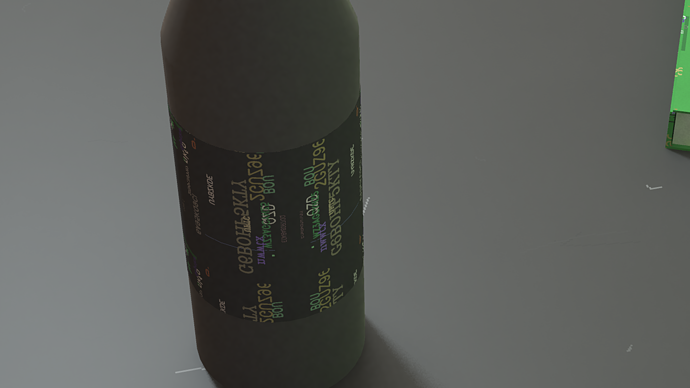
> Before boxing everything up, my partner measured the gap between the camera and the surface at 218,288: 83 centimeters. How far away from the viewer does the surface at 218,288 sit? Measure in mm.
830 mm
